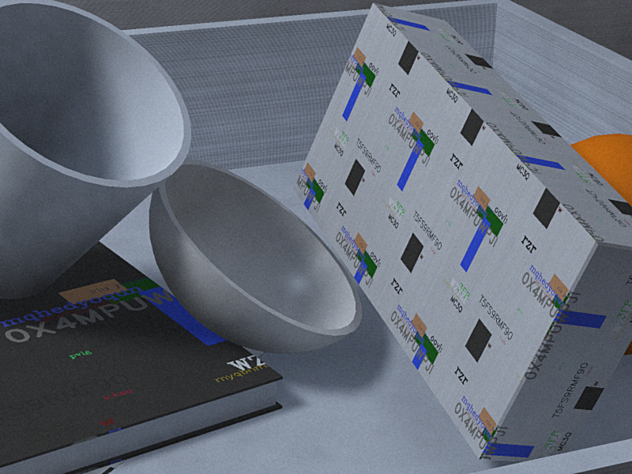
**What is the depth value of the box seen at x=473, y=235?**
~492 millimeters

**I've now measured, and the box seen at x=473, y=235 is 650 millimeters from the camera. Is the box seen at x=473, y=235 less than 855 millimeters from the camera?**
yes

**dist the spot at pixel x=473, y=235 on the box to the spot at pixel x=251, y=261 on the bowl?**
~158 millimeters

